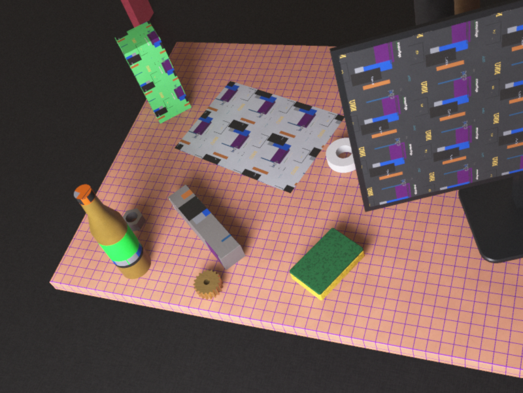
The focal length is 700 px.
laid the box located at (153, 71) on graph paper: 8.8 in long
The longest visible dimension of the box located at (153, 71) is 8.8 in.
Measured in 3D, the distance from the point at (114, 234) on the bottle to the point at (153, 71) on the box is 16.8 in.
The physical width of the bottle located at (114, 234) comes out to 2.5 in.
